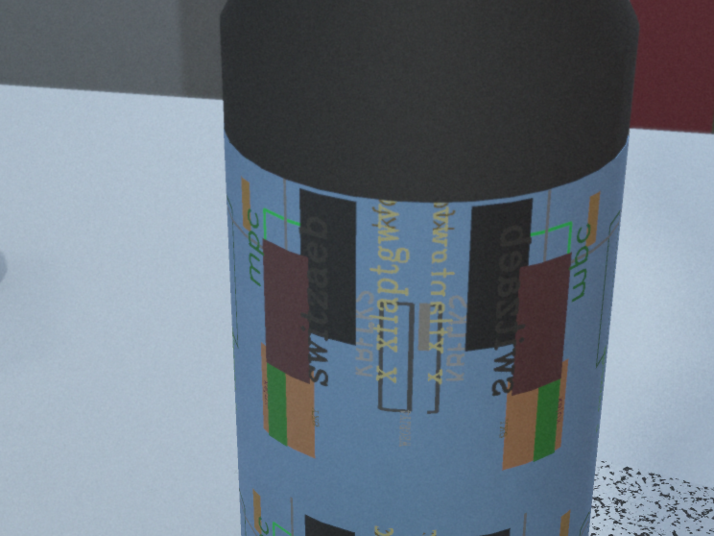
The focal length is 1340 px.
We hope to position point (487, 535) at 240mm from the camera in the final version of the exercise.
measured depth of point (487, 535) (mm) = 203
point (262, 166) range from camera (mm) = 184
